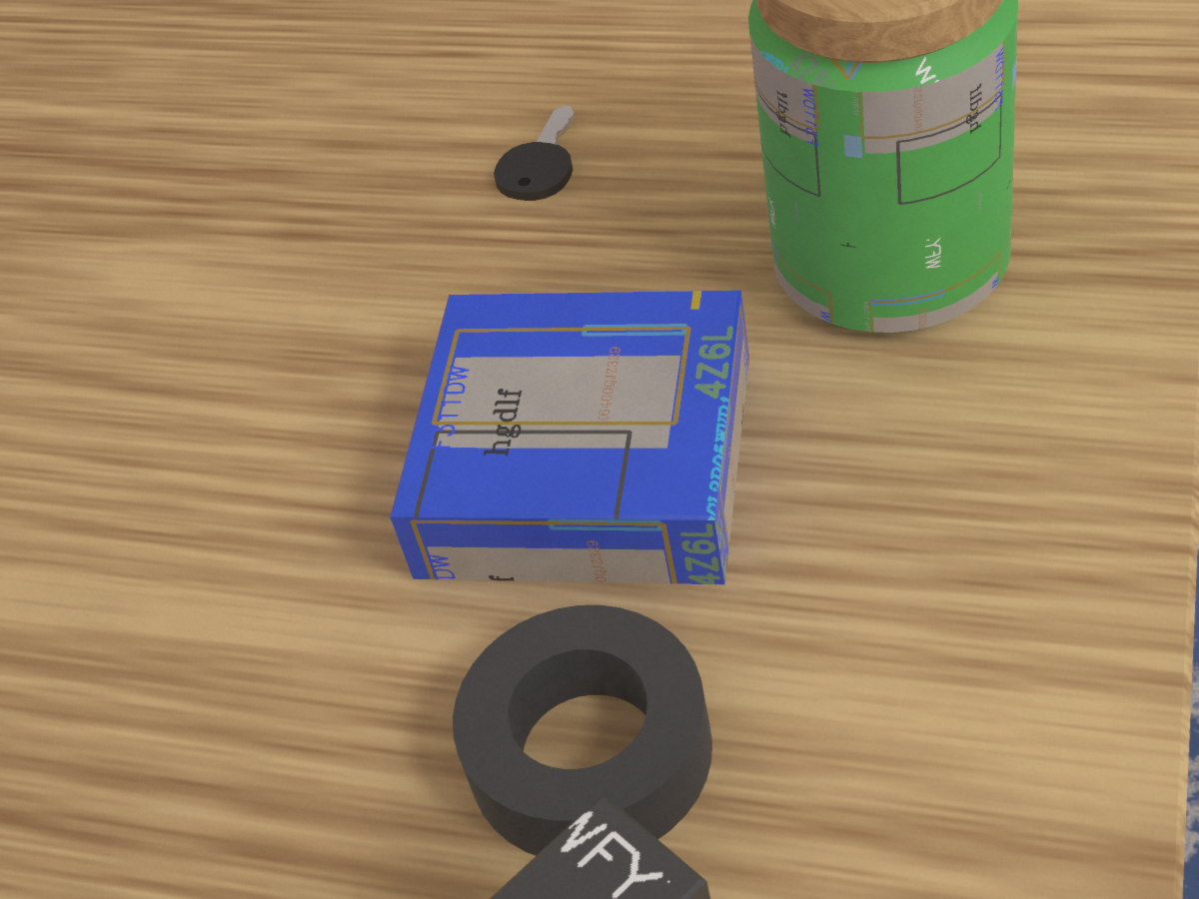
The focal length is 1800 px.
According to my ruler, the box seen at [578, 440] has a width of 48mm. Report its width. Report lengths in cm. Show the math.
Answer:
True size = 4.8 cm (from the question)
Answer: 4.8 cm
